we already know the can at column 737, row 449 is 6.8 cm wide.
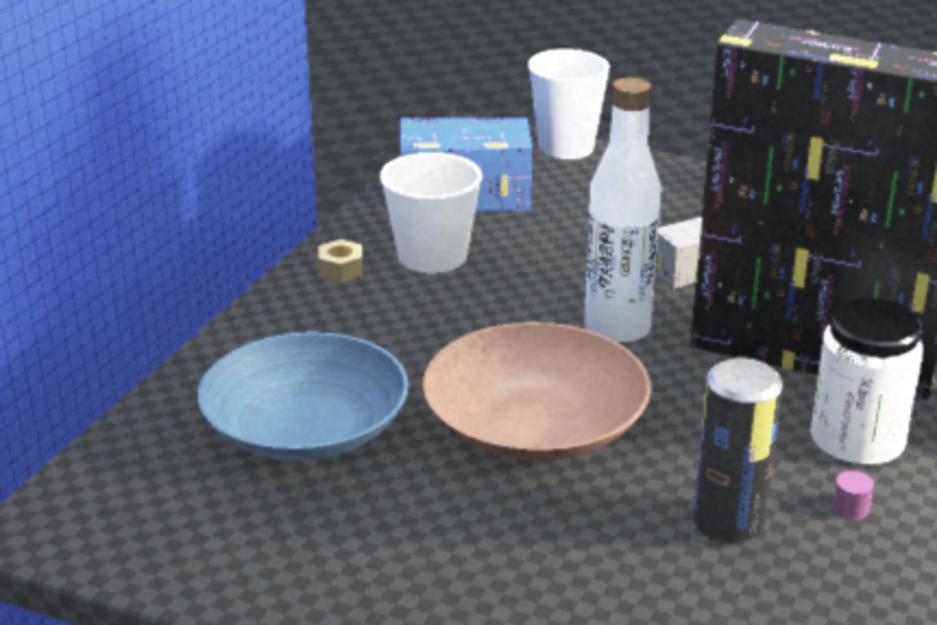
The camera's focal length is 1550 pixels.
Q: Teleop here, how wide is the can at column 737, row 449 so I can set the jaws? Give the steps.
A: Physical size: about 6.8 cm, as given
There's nothing to calculate: the width is 6.8 cm.
